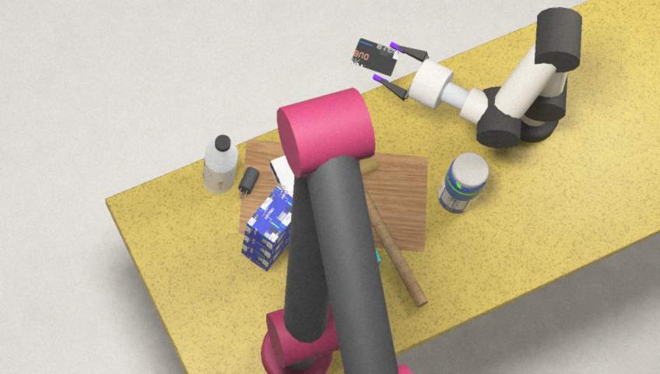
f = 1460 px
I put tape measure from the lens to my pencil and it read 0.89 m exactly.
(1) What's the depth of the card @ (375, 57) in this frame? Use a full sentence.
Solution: The camera sees the card @ (375, 57) at a depth of 2.87 m.
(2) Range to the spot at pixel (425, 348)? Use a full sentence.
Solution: The spot at pixel (425, 348) sits 3.49 m from the camera.
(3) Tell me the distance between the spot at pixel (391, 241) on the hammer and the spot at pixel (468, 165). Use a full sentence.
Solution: The segment joining the spot at pixel (391, 241) on the hammer and the spot at pixel (468, 165) has a length of 0.22 m.
